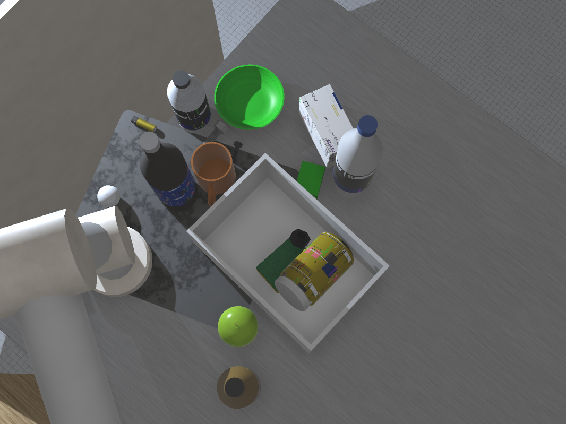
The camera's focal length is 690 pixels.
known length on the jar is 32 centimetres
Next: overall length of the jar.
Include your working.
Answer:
Actual size ≈ 32.0 cm, as given
So the length is 32.0 cm.
